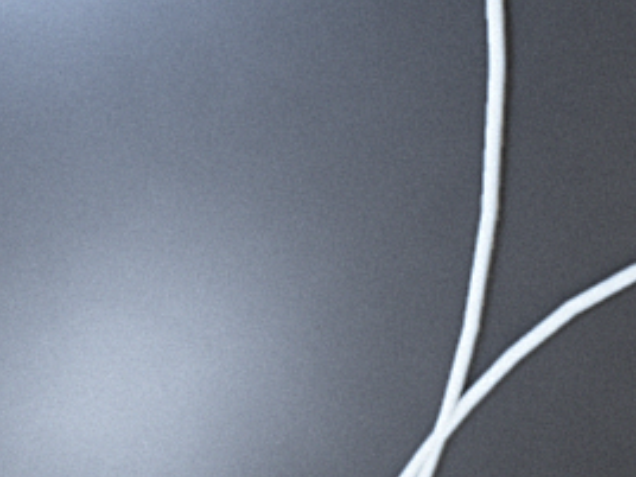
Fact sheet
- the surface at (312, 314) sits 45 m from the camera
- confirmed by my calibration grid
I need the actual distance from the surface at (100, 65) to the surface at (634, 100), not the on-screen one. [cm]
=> 21.5cm
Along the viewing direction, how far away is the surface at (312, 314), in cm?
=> It looks closer to 45cm, so I'd double-check that 45 m.
